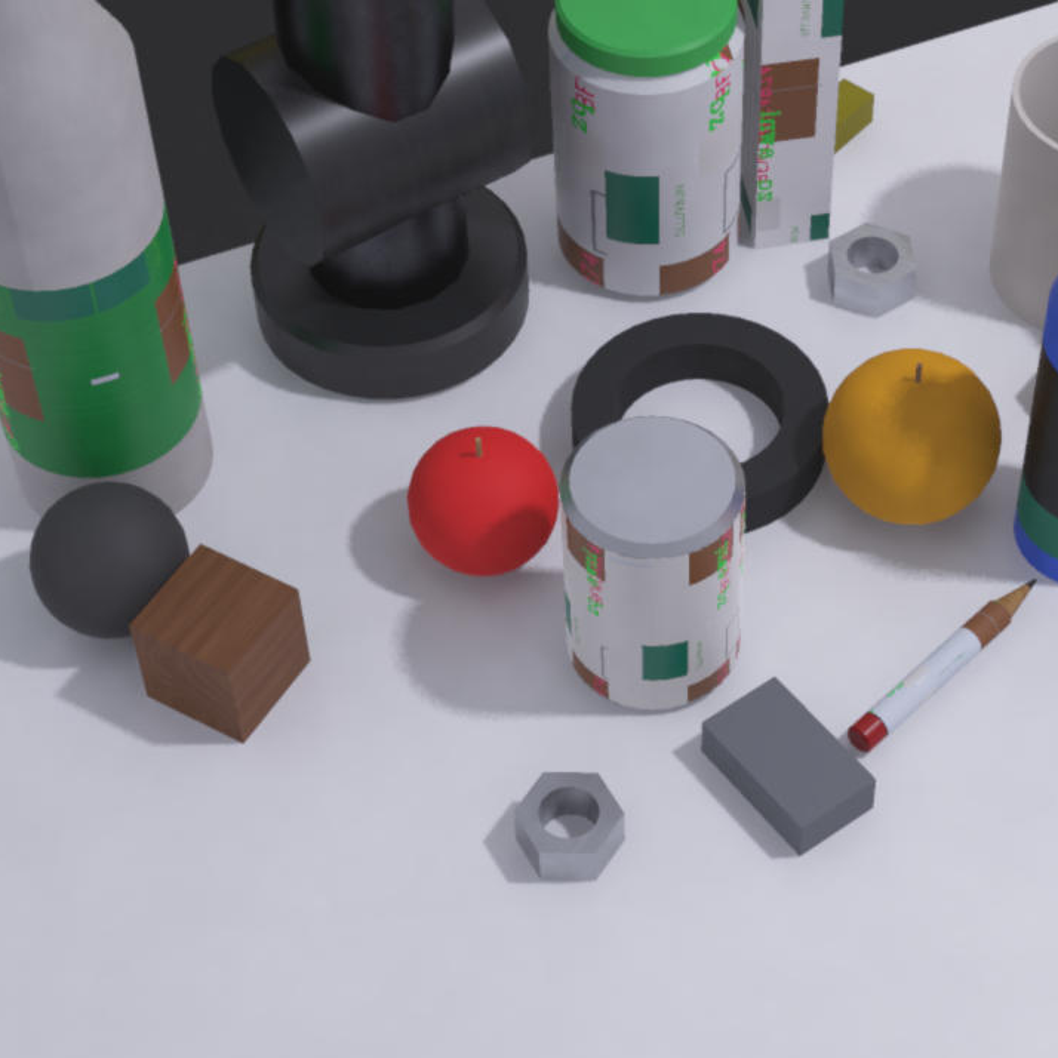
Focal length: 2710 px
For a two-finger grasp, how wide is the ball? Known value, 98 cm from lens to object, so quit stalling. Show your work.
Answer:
Depth = 98.0 cm (from the question)
Endpoints: (45, 512), (155, 593)
Apparent size = sqrt((155 - 45)^2 + (593 - 512)^2) = 137 px
Actual size = depth * apparent size / focal length = 98.0 * 137 / 2710 = 5.0 cm
